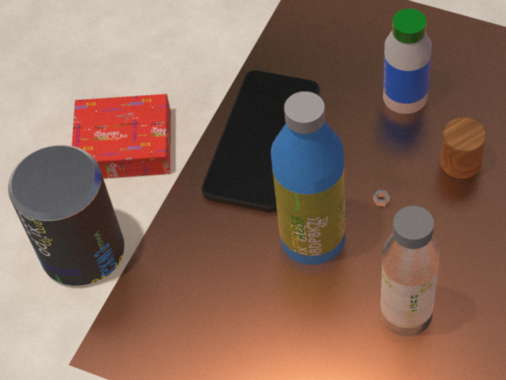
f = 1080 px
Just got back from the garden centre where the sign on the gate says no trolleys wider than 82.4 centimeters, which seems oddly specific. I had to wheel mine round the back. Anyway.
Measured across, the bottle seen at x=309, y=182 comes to 5.6 centimeters.
